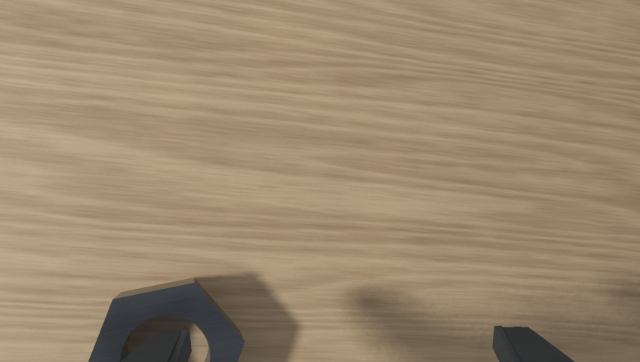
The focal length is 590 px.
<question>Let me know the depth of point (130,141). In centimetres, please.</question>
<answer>18.5 cm.</answer>
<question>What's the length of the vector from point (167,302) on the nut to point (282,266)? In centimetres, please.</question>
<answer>4.2 cm.</answer>
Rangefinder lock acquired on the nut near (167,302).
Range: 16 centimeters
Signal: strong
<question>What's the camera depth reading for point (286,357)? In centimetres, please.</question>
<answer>18.5 cm.</answer>
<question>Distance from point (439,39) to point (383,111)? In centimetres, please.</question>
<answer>3.4 cm.</answer>
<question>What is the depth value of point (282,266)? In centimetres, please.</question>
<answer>18.7 cm.</answer>
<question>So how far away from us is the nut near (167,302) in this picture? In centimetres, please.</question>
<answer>16 cm.</answer>
